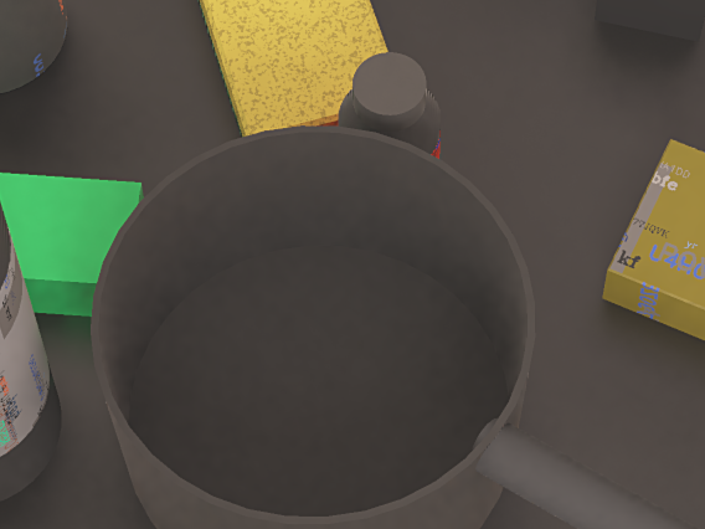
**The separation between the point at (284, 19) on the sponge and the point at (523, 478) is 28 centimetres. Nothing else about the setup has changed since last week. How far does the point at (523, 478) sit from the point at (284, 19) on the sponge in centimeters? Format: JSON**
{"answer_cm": 28}

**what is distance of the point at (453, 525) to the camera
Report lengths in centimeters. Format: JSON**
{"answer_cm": 94.5}

